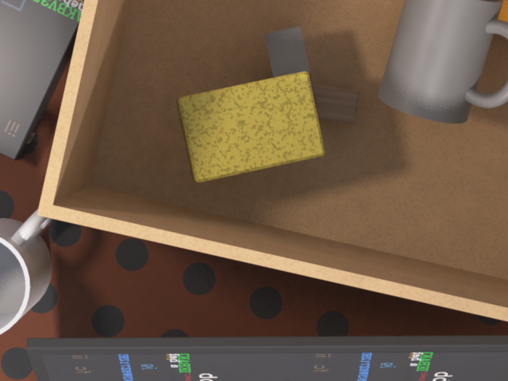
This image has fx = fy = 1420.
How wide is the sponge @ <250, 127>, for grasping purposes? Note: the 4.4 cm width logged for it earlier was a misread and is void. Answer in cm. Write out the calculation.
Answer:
Distance ≈ 100.3 cm
Opposite edges: (241, 84), (259, 168)
Apparent size = √((259 − 241)² + (168 − 84)²) = 86 px
Physical size = distance × apparent size / focal length = 100.3 × 86 / 1420 = 6.1 cm
